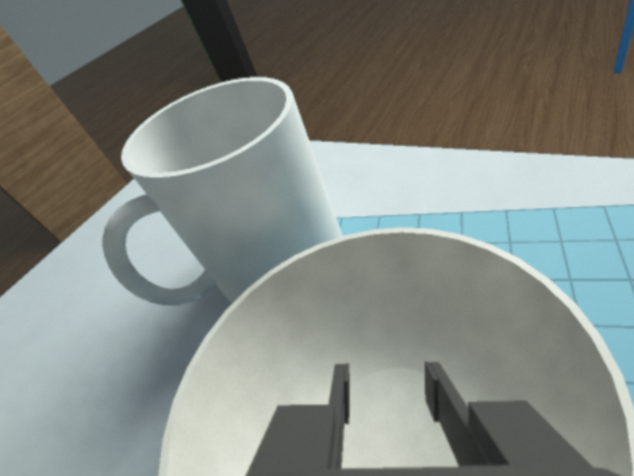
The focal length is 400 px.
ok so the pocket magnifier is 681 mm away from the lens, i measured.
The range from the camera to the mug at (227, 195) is 186 mm.
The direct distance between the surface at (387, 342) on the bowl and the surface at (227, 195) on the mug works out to 108 mm.
